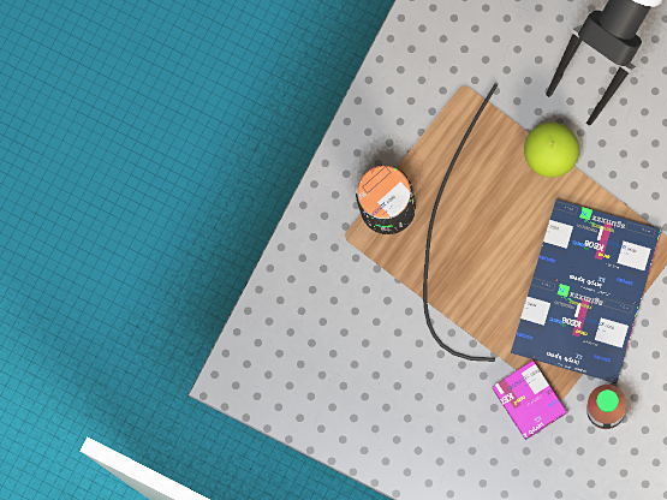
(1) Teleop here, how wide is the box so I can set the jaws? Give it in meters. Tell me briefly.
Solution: Around 0.07 m across.
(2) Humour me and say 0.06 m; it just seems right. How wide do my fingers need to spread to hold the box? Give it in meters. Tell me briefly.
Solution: 0.07 m wide.
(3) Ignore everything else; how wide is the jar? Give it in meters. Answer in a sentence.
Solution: It's about 0.08 m across.
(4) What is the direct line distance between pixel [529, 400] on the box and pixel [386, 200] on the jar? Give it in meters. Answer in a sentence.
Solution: My estimate is 0.36 m.
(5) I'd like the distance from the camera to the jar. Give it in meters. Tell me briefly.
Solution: Estimated at 4.66 m.
